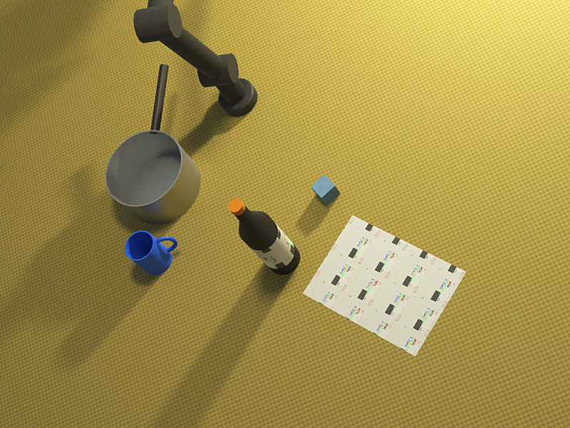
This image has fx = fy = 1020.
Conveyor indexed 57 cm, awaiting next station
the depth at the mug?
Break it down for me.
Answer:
Physical span ~ 11.4 cm
Edge pixels: (125, 243), (171, 259)
Span in pixels = sqrt((171 - 125)**2 + (259 - 243)**2) = 49 px
Distance from the camera = focal length * physical span / span in pixels = 1020 * 11.4 / 49 = 237.3 cm
